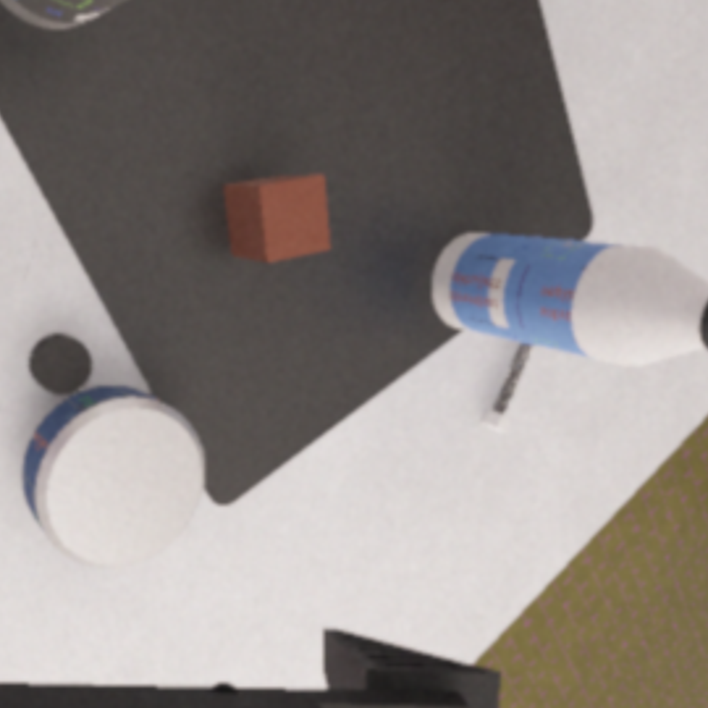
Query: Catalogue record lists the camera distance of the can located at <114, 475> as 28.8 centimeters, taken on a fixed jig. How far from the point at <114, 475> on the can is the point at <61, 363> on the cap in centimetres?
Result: 4.7 centimeters.
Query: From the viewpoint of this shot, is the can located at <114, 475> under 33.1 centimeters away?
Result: Yes.
